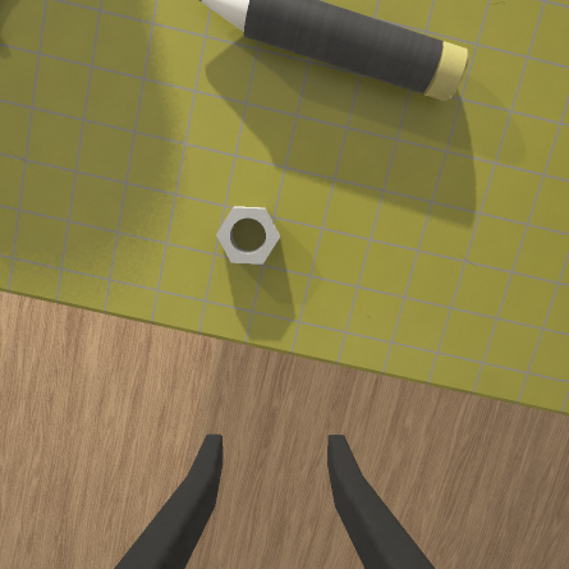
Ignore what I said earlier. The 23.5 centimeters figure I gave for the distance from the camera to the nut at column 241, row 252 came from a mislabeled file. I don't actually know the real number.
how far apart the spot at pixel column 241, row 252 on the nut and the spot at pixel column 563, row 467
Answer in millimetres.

1163 millimetres

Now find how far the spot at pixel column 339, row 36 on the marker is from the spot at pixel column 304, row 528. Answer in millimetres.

1128 millimetres

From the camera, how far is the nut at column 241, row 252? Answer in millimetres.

174 millimetres

